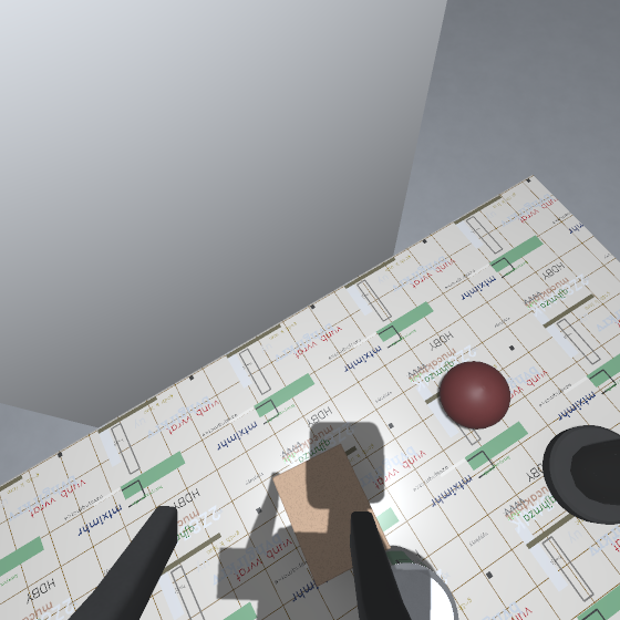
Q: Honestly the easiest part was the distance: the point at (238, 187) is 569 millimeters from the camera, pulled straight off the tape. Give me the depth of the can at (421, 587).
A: ~282 millimeters
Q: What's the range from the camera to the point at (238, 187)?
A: 569 millimeters
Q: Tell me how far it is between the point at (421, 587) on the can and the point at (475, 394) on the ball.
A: ~150 millimeters
